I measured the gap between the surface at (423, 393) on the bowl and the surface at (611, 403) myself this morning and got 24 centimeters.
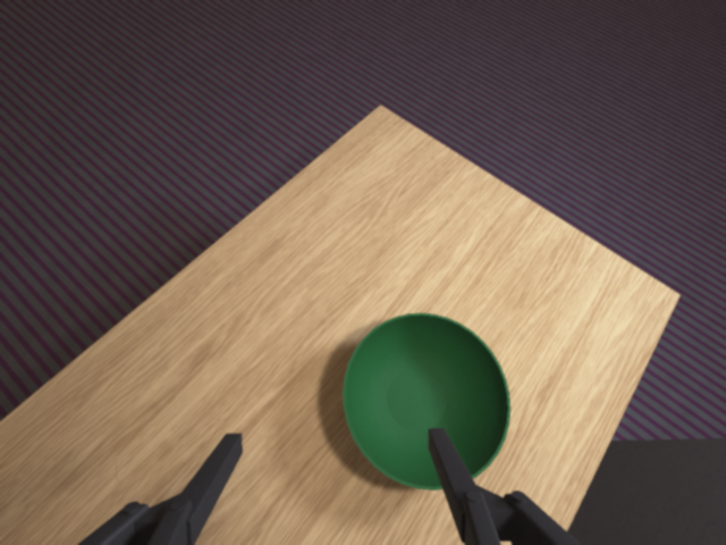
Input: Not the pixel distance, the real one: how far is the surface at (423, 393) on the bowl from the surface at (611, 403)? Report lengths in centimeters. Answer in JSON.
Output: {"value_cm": 24}
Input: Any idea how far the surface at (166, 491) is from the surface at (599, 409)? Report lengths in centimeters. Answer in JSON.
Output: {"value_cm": 51.7}
